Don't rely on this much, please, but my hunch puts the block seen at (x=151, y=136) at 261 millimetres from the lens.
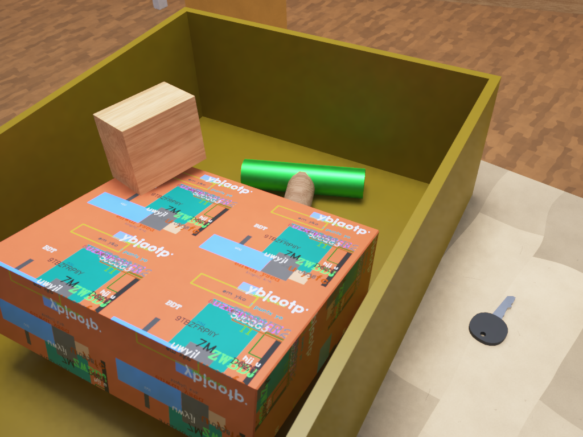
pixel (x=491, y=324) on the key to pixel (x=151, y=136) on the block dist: 277 millimetres
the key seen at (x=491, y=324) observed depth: 423 millimetres
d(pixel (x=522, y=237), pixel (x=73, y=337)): 359 millimetres
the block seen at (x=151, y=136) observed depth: 408 millimetres
